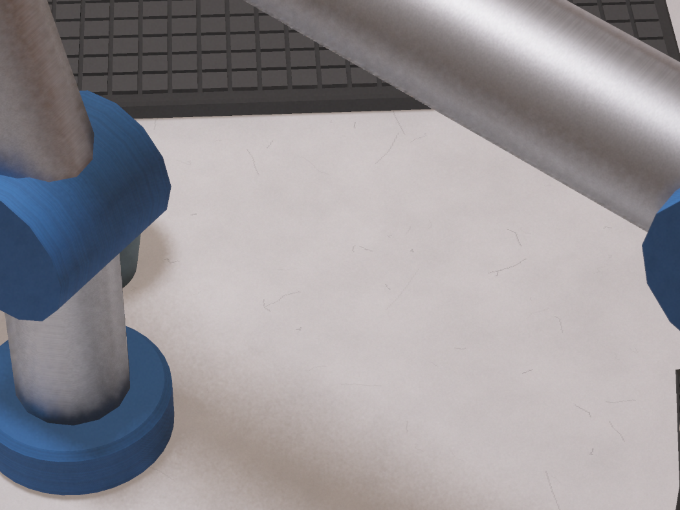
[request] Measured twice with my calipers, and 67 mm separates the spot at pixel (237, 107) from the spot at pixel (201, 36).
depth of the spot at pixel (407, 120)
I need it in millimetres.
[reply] The depth is 1432 mm.
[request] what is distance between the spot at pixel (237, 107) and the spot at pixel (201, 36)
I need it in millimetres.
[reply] The answer is 67 mm.
